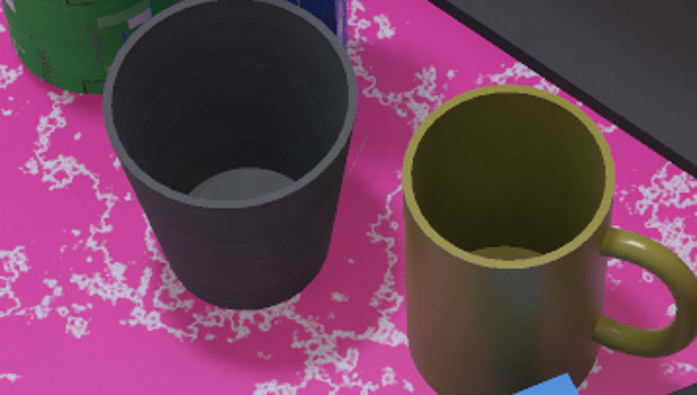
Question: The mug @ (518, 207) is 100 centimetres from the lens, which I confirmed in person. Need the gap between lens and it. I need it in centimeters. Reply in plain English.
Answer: It's 100 centimetres, as stated.

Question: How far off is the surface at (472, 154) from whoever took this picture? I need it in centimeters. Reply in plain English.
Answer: 96.7 centimetres.

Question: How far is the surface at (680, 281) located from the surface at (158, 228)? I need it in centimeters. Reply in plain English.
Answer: It comes to 17.6 centimetres.

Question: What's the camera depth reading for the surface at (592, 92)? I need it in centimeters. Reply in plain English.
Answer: 104.9 centimetres.

